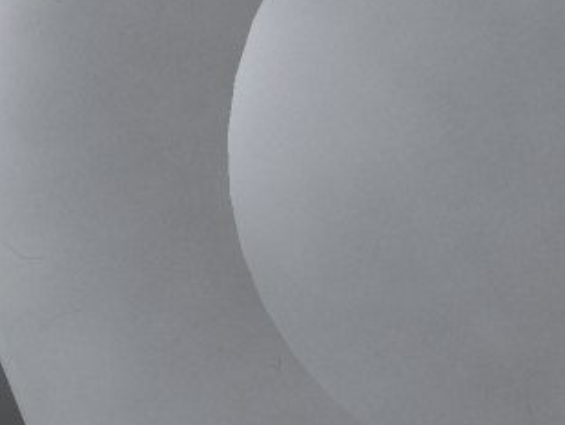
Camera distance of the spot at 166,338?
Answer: roughly 22.5 cm
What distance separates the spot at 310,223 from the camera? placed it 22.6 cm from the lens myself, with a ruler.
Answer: 22.6 cm
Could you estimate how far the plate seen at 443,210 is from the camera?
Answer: roughly 22.1 cm
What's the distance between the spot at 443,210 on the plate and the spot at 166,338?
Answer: roughly 6.3 cm
